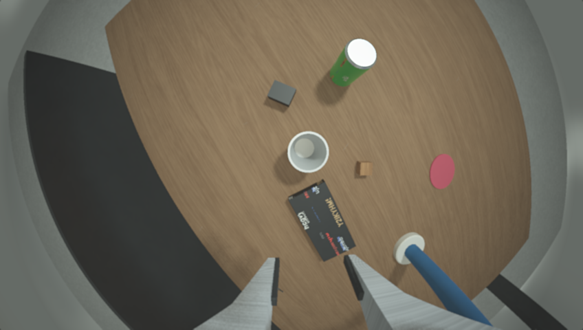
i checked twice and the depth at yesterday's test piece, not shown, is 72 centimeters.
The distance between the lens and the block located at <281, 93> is 37.3 centimeters.
